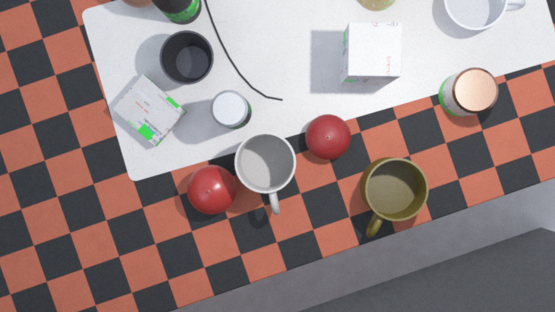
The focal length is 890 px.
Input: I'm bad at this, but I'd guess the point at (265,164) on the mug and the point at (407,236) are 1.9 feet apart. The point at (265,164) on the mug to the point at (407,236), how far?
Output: 2.5 feet.
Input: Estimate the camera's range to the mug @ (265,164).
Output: 4.5 feet.
